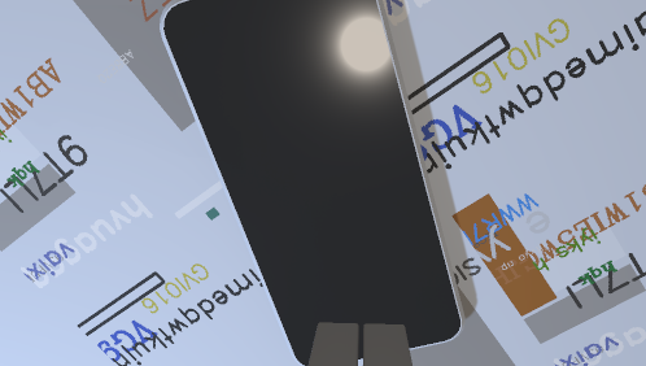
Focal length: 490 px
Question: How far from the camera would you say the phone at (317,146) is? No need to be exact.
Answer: 17 cm

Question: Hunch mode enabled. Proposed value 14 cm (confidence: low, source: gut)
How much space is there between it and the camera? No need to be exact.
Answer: 17 cm

